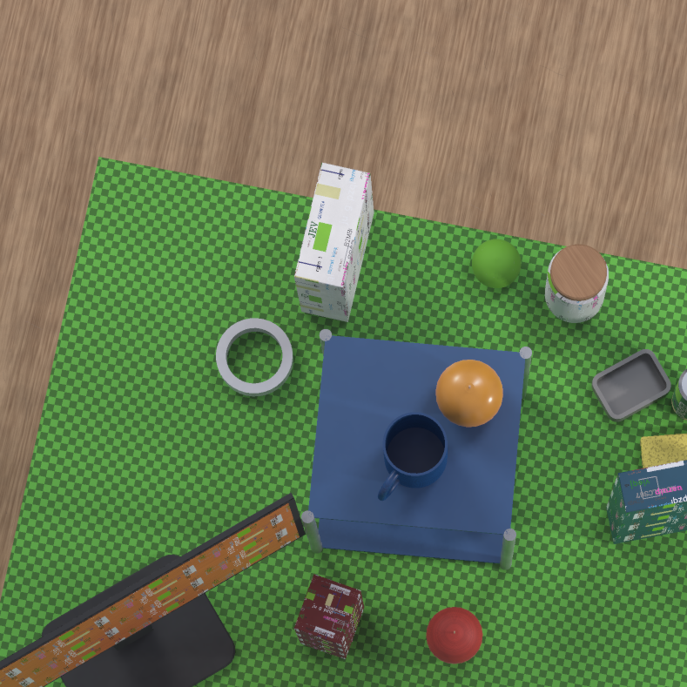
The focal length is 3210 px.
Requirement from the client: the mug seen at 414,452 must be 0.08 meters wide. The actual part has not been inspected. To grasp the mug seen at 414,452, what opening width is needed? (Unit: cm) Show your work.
Distance ≈ 401.1 cm
Edge pixels: (384, 454), (446, 460)
Size in the image = √((446 - 384)² + (460 - 454)²) = 62 px
Real size = distance × size in the image / focal length = 401.1 × 62 / 3210 = 7.7 cm
